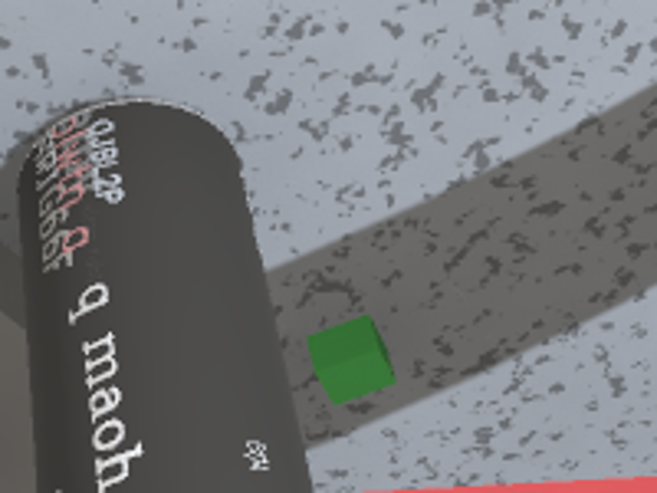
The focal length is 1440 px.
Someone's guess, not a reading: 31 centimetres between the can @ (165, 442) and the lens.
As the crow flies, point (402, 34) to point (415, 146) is 4 centimetres.
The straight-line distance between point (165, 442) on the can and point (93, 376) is 2 centimetres.
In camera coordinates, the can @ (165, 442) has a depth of 26 centimetres.
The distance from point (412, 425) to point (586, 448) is 6 centimetres.
